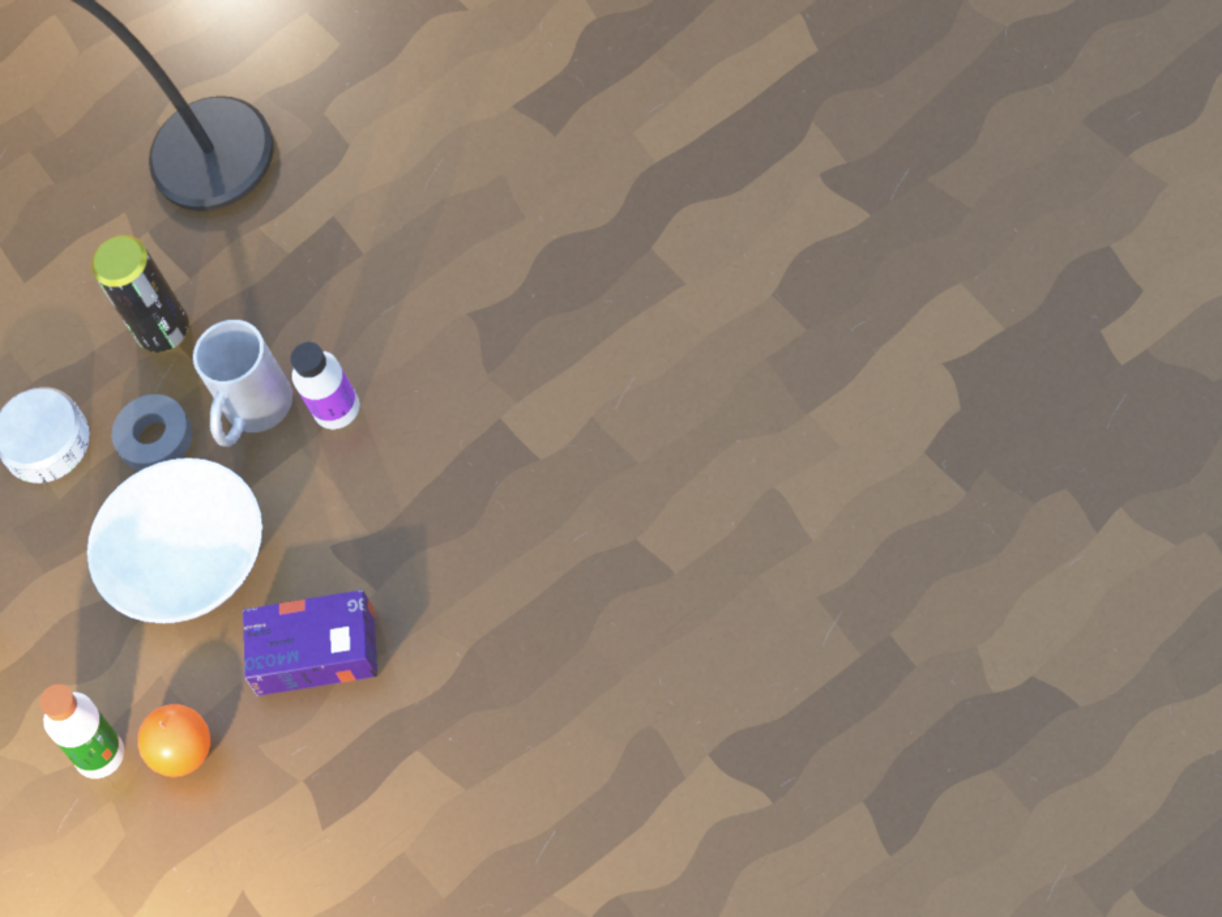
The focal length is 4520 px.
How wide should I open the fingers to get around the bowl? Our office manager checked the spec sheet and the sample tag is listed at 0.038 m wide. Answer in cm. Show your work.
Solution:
Distance ≈ 404.8 cm
Edges: (89, 540), (259, 540)
Size in pixels = 259 - 89 = 170 px
True size = distance · size in pixels / focal length = 404.8 · 170 / 4520 = 15.2 cm
